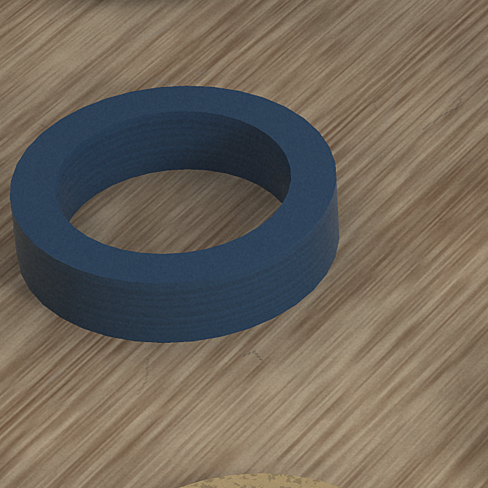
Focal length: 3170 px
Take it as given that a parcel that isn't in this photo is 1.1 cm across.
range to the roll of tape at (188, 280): 97.4 cm.
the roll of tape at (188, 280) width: 10.3 cm.
